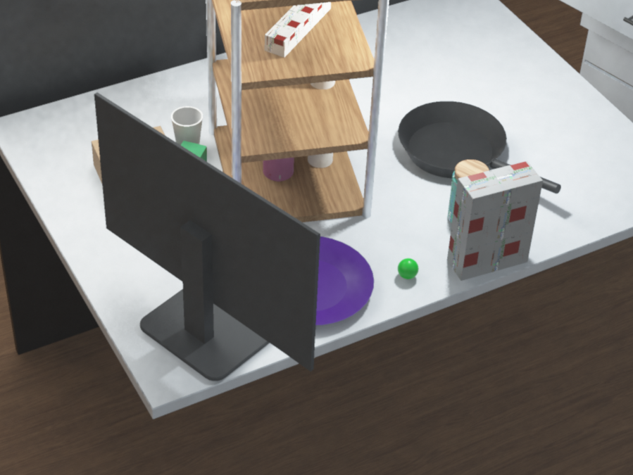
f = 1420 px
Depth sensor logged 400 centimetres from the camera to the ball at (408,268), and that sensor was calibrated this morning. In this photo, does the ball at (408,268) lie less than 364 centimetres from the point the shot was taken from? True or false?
false
